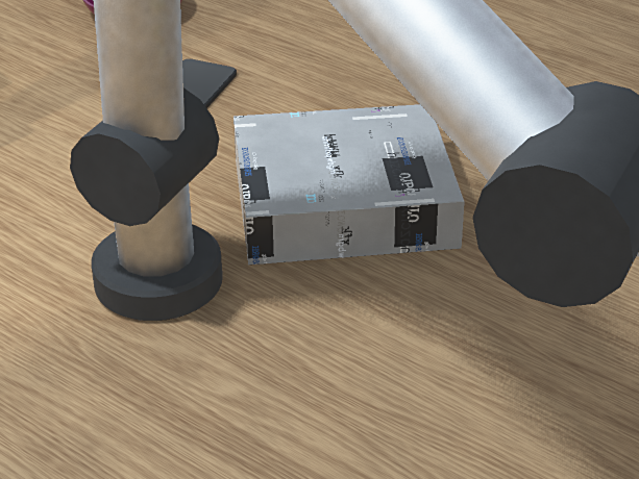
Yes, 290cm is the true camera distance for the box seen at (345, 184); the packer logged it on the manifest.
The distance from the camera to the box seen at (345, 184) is 290cm.
